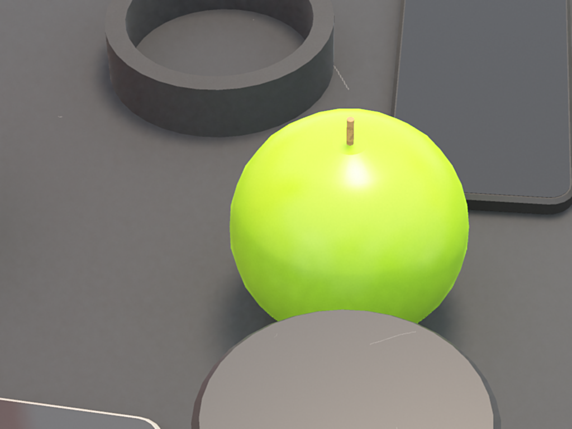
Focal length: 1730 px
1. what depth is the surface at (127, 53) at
Roughly 0.682 m from the viewpoint.
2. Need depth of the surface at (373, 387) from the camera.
0.42 m or so.
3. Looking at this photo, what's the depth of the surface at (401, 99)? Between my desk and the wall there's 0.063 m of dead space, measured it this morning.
The surface at (401, 99) sits about 0.684 m away.
